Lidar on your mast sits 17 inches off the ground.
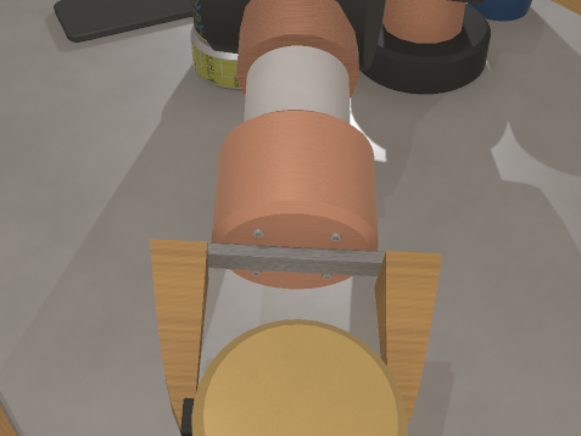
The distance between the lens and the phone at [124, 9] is 29.2 inches.
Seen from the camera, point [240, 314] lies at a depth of 19.3 inches.
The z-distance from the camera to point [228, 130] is 24.5 inches.
